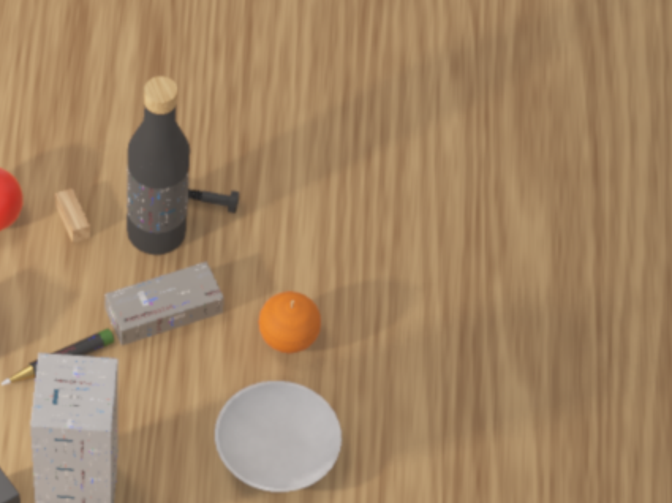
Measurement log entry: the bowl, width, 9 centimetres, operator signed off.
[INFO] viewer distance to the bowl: 169 centimetres
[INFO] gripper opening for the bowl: 9 centimetres
